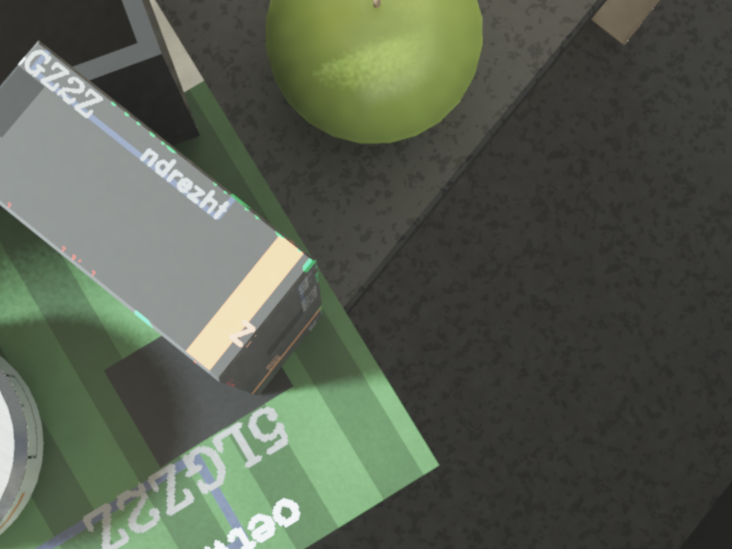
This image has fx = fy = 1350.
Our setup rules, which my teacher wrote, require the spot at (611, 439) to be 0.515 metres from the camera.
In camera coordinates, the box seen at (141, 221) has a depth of 0.348 metres.
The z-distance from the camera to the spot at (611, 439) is 1.209 metres.
